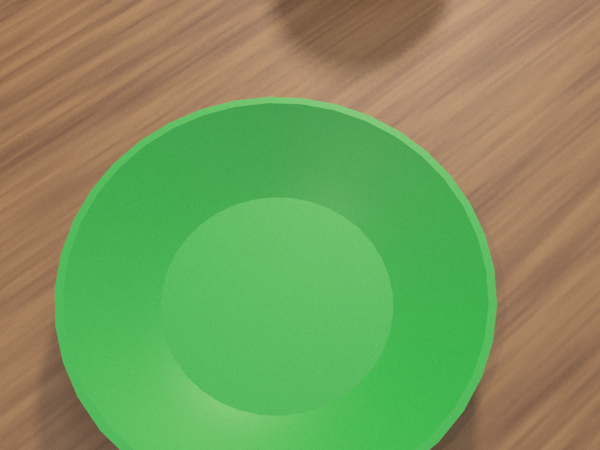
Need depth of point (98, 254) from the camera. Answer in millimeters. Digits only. 304
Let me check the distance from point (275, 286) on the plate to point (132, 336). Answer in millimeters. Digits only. 56
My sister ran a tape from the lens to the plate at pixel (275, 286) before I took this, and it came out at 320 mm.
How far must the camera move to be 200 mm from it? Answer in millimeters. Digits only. 120
